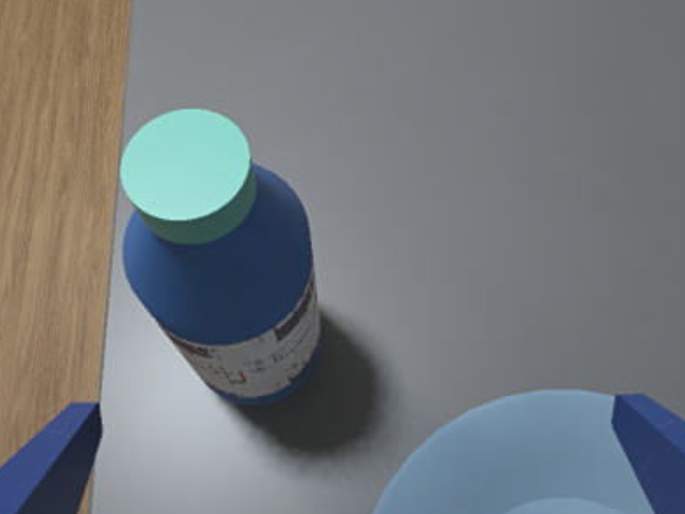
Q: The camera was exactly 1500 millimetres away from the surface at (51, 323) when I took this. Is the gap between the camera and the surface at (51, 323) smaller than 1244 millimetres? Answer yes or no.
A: No
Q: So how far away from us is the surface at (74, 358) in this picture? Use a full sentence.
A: The depth of the surface at (74, 358) is 1469 millimetres.
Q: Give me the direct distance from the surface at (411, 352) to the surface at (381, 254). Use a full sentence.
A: The surface at (411, 352) and the surface at (381, 254) are 54 millimetres apart.
